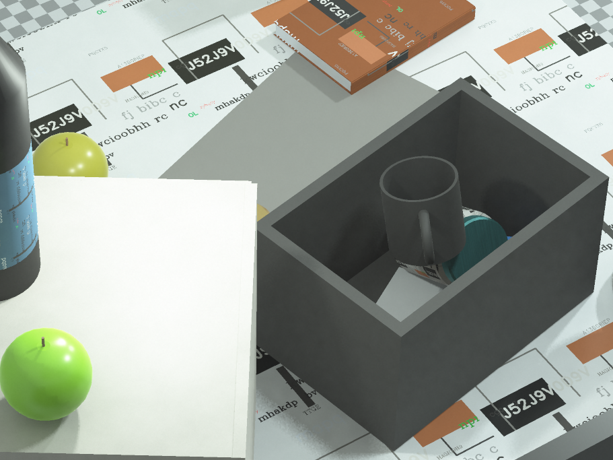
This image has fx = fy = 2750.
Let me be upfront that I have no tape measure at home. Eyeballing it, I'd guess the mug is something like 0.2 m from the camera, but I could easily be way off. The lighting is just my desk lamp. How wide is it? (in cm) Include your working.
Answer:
Distance from the camera ≈ 268.0 cm
Endpoints: (384, 216), (462, 205)
Apparent size = sqrt((462 - 384)^2 + (216 - 205)^2) = 79 px
Actual size = distance from the camera * apparent size / focal length = 268.0 * 79 / 2750 = 7.7 cm
